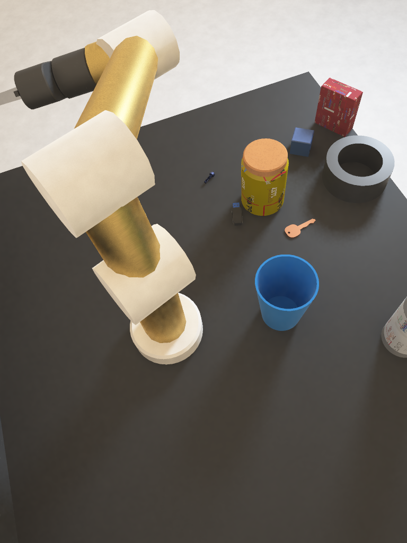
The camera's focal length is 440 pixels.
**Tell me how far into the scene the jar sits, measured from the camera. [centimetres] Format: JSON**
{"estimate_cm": 69.5}

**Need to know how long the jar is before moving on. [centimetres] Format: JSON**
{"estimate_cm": 13.1}

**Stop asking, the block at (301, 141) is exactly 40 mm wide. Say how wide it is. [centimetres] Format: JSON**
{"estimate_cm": 4}

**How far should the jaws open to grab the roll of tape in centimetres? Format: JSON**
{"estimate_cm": 12}

